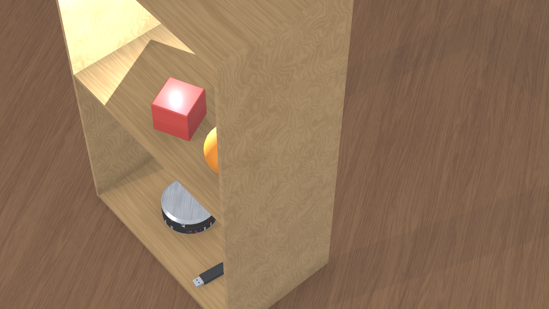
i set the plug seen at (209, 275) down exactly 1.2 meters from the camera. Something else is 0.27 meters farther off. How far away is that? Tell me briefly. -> Going by the figure you gave, it's 1.47 meters.
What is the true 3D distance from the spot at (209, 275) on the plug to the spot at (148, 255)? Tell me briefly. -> Straight line: 0.08 meters.
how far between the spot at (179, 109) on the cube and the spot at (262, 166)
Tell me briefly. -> 0.11 meters
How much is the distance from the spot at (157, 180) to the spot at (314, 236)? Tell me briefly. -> 0.24 meters
